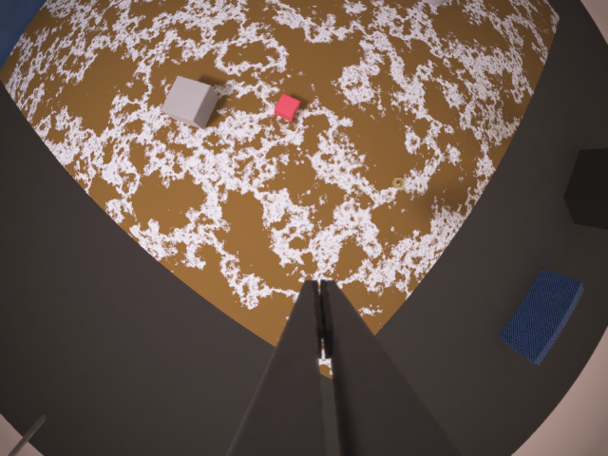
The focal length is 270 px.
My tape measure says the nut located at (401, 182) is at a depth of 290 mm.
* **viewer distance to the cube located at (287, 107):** 252 mm
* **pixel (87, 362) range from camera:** 1116 mm
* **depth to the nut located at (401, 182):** 290 mm
